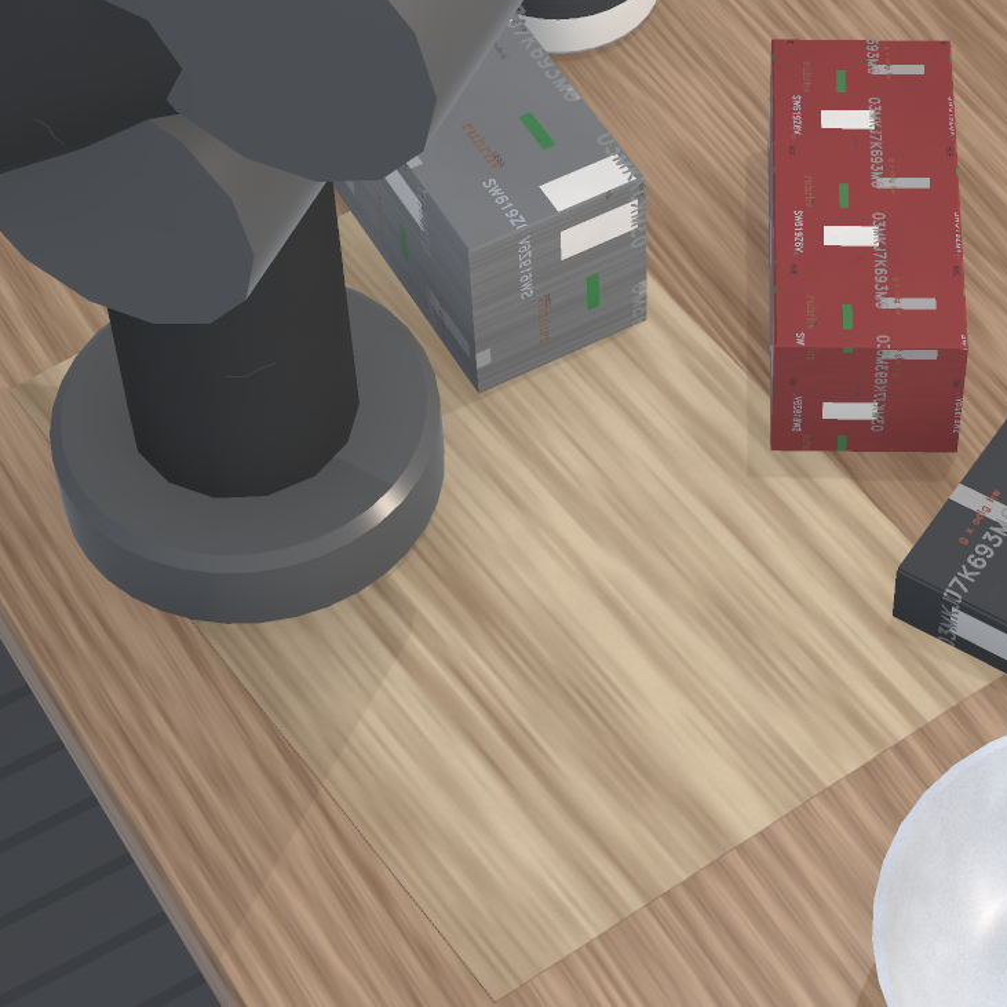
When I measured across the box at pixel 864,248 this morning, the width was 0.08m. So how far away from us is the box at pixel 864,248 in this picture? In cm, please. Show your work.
Physical size ≈ 8.0 cm (given)
Endpoints: (769, 245), (962, 245)
Apparent size = 962 - 769 = 193 px
Focal length ≈ 3270 px
Depth = focal length · physical size / apparent size = 3270 · 8.0 / 193 = 135.5 cm
